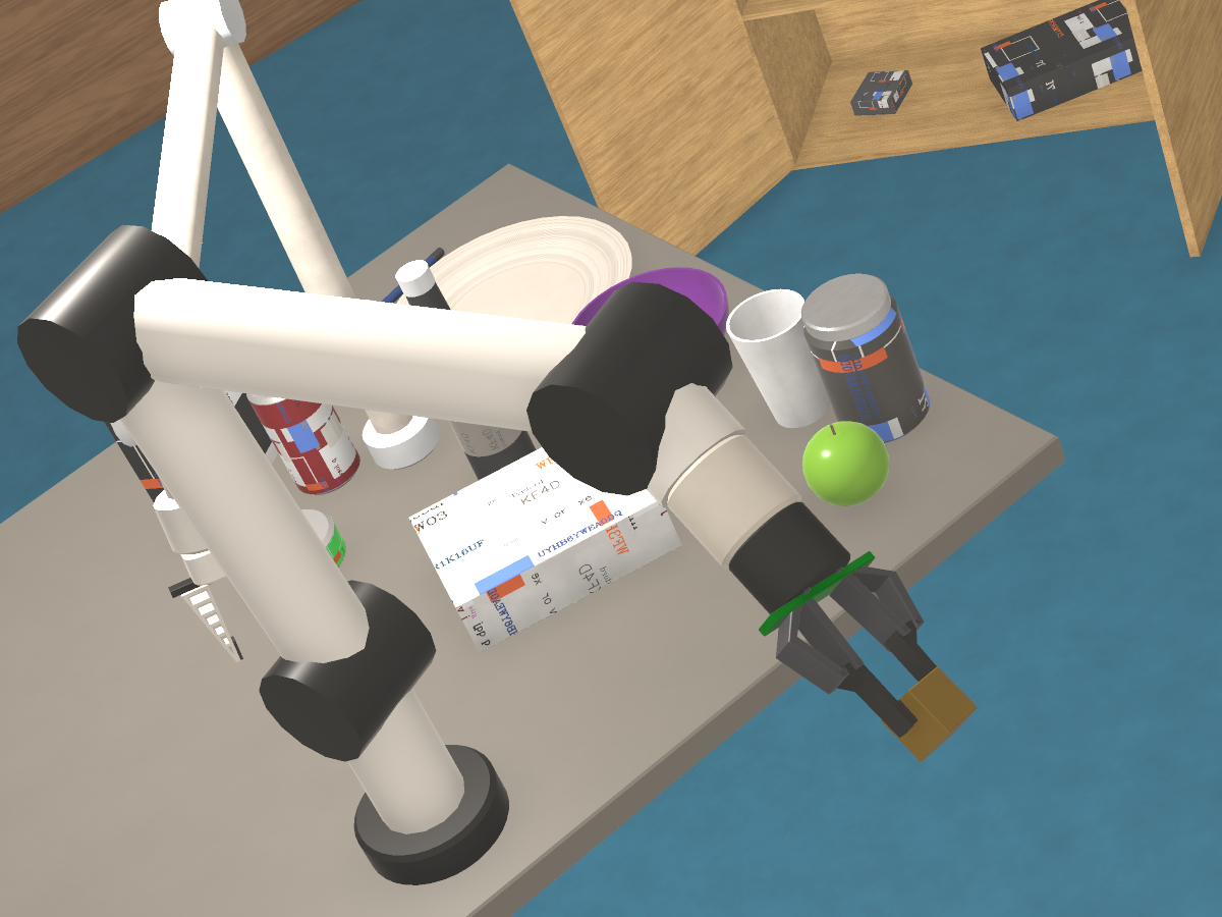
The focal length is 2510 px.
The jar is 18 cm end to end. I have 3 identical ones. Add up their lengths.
54 cm.
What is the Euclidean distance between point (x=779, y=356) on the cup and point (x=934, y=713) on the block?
87 cm.
